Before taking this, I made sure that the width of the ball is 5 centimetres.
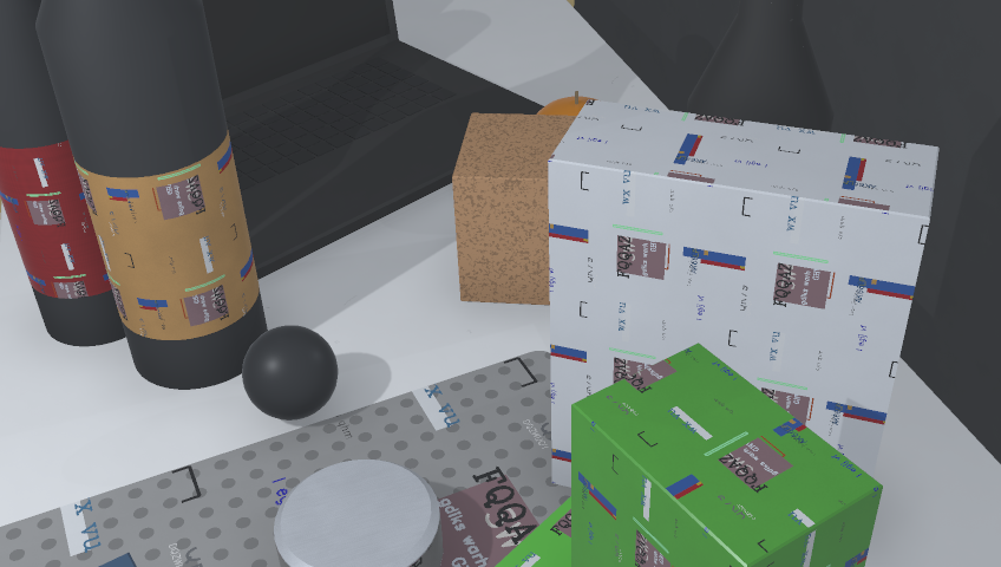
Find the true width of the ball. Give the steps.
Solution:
Physical size = 5.0 cm (your figure)
So the width is 5.0 cm.
